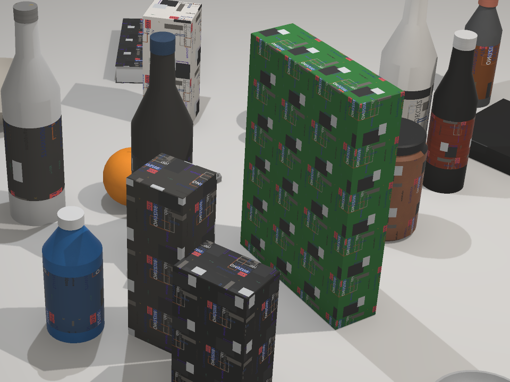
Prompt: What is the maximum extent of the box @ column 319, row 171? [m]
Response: ~0.32 metres.

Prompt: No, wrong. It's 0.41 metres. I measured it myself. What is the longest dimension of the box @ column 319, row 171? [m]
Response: 0.41 metres.

